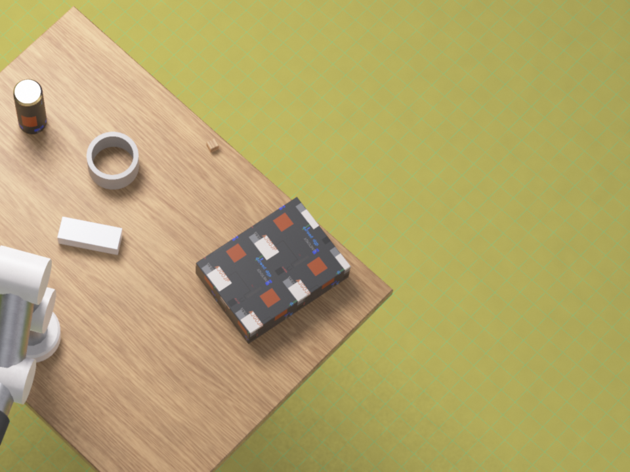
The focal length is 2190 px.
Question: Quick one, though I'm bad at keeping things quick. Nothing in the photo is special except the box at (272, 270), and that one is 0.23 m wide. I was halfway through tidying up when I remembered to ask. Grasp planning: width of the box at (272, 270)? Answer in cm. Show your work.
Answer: Real size ≈ 23.0 cm (as stated)
There's nothing to calculate: the width is 23.0 cm.
